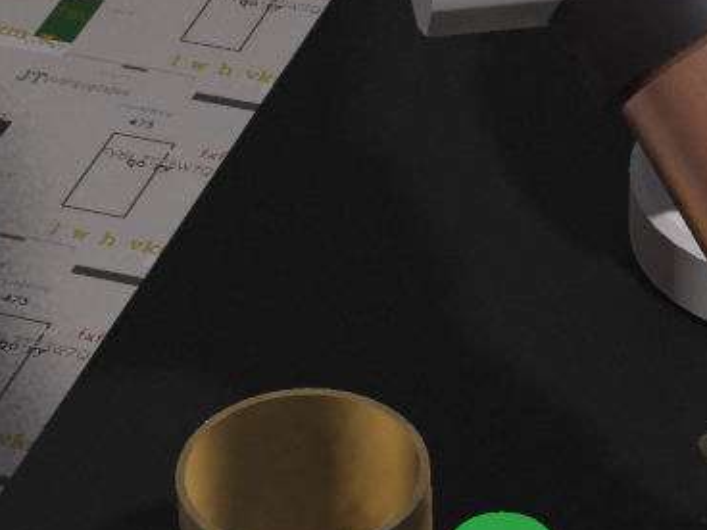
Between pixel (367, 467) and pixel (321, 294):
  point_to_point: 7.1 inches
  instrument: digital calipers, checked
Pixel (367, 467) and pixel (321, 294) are 7.1 inches apart.
